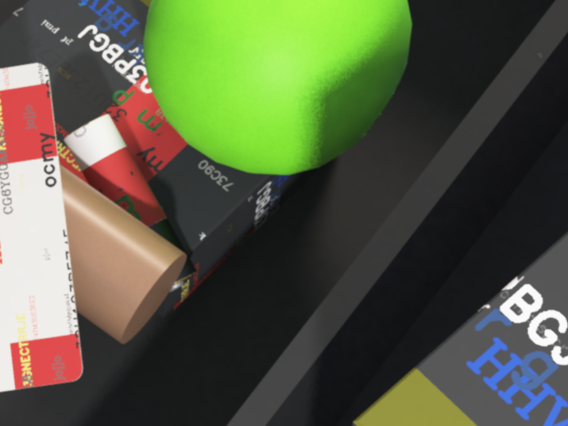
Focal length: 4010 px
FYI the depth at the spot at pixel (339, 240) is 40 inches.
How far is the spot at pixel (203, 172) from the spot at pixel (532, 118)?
It comes to 3.3 inches.
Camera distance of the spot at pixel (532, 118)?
That's 39.2 inches.
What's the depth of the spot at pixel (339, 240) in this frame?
No need to estimate: it's 40 inches.
